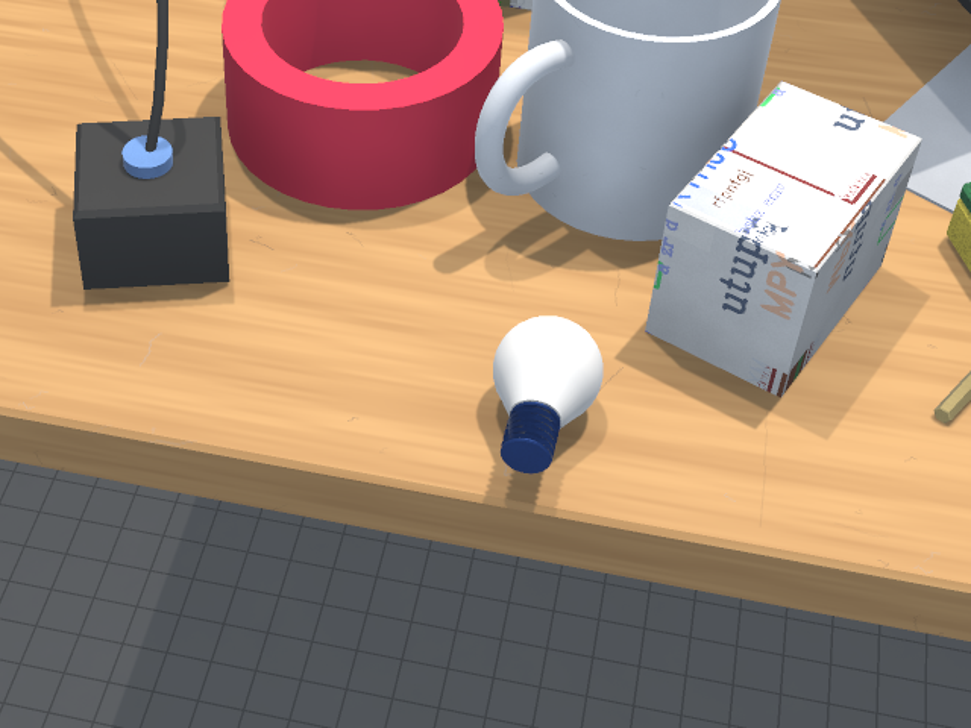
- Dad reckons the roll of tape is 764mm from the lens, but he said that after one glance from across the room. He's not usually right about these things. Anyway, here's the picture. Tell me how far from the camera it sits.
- 620mm
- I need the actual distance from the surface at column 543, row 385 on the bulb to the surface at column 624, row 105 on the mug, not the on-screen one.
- 110mm
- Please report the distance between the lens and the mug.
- 595mm
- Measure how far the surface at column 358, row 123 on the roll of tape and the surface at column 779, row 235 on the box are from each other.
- 155mm
